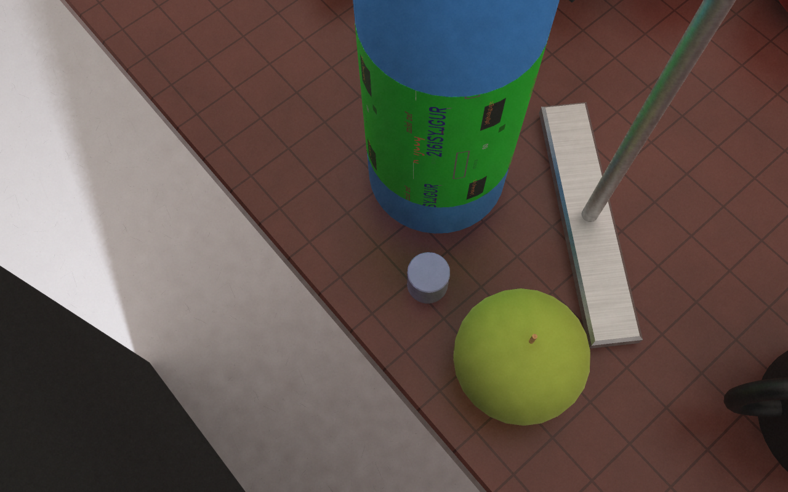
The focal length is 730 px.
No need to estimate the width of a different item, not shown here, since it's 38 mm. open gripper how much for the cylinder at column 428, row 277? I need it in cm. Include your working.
Depth ~ 41.9 cm
Opposite edges: (407, 276), (449, 279)
Span in the image = sqrt((449 - 407)**2 + (279 - 276)**2) = 42 px
Actual span = depth * span in the image / focal length = 41.9 * 42 / 730 = 2.4 cm
